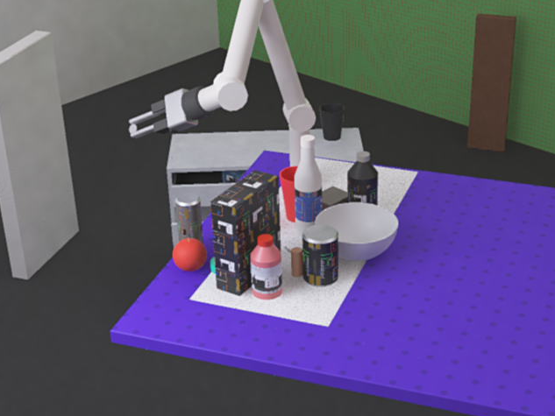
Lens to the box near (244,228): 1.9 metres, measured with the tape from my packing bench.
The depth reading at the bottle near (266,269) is 1.9 metres.
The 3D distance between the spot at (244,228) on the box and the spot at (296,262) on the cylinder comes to 0.15 metres.
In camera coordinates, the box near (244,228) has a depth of 1.9 metres.
